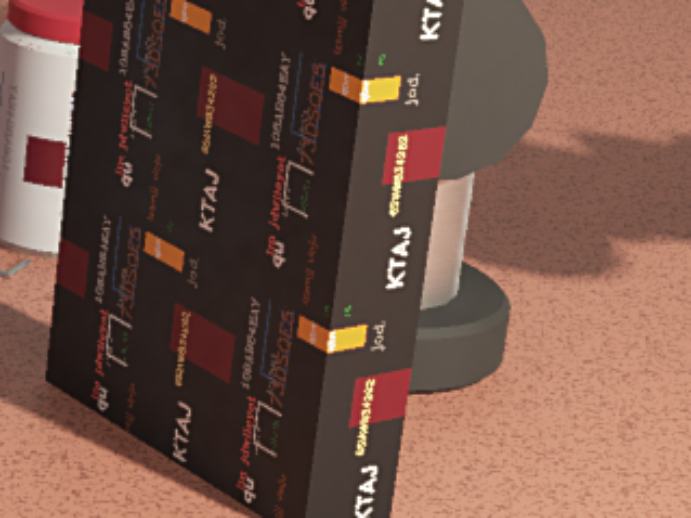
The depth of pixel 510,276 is 1.65 m.
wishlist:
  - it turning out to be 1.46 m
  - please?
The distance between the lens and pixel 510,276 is 1.65 m.
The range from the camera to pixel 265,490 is 1.31 m.
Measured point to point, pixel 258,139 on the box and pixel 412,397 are 0.23 m apart.
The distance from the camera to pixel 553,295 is 1.63 m.
